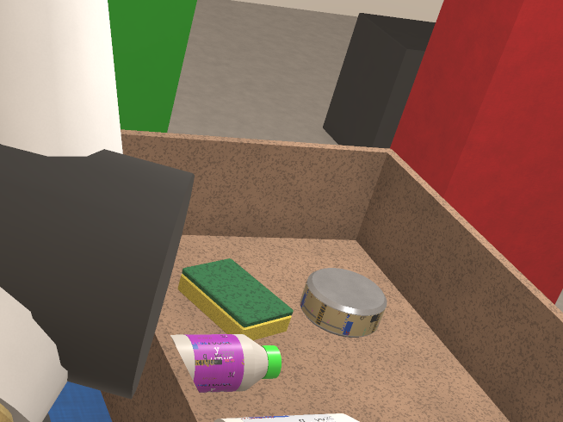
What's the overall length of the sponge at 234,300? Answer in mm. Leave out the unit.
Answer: 109
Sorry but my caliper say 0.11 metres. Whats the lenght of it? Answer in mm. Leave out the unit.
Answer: 110
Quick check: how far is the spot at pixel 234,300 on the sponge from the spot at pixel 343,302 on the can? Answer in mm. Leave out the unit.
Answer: 114
